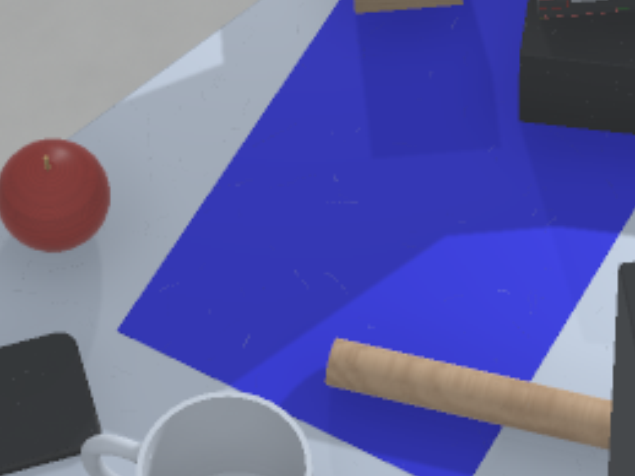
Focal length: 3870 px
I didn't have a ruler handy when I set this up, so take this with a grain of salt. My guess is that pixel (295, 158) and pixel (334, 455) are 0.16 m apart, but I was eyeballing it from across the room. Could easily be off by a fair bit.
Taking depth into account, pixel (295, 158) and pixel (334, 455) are 0.18 m apart.
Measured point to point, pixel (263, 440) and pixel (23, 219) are 0.18 m apart.
